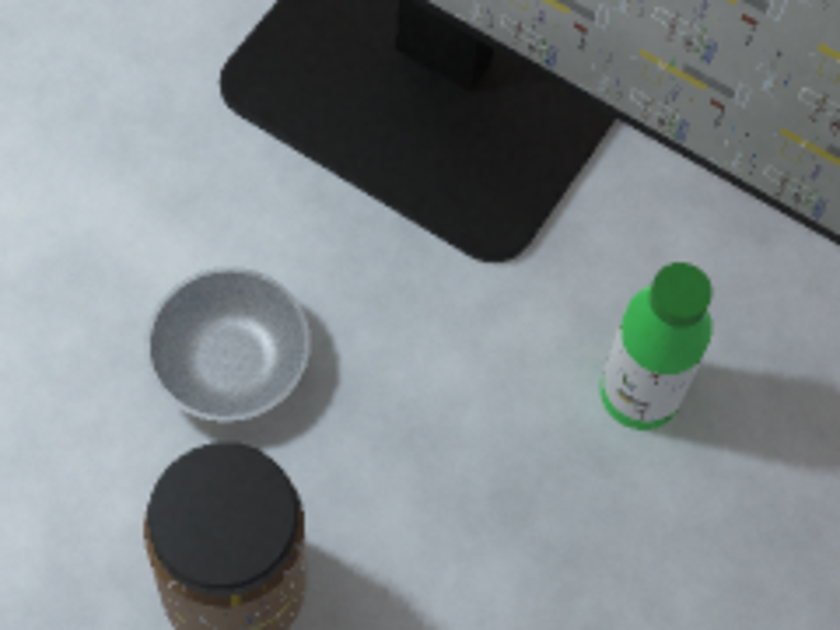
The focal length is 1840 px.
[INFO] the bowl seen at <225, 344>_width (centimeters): 9.3
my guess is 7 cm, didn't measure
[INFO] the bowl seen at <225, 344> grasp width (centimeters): 9.3
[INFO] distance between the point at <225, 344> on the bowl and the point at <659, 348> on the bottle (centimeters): 25.5
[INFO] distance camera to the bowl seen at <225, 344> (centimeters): 105.2
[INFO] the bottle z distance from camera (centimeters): 94.2
